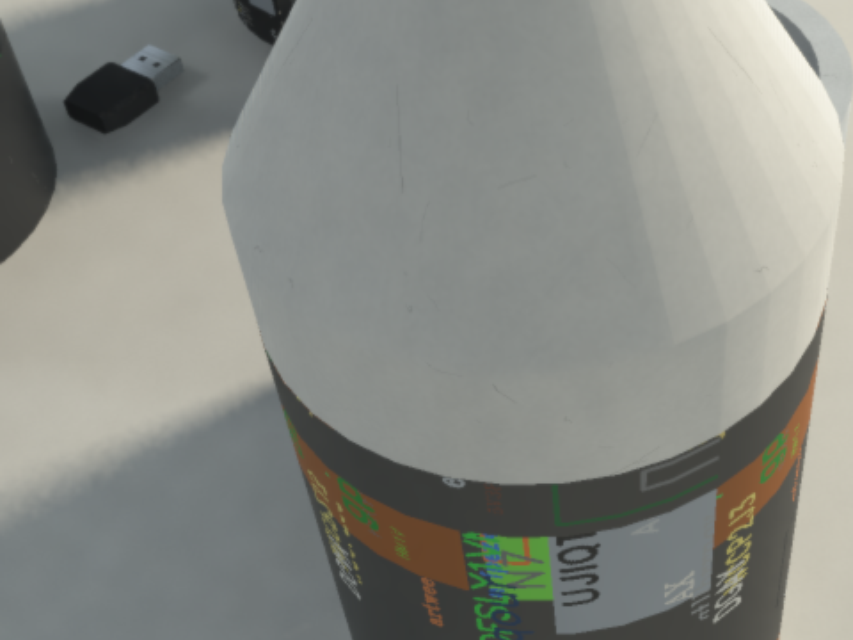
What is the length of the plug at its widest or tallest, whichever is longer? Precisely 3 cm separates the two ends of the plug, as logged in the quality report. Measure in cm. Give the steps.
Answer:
True size = 3.0 cm (your figure)
No estimate is needed, so the answer is 3.0 cm.
